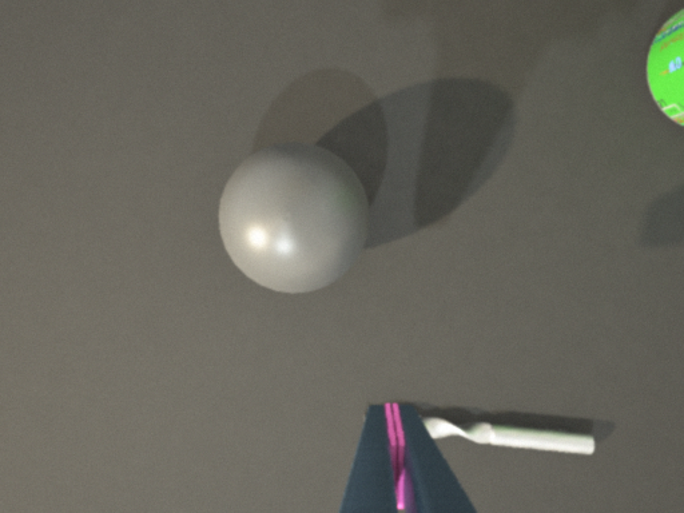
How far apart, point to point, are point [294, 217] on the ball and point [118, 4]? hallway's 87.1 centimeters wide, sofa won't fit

13.5 centimeters

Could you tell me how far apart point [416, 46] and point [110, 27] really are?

13.1 centimeters

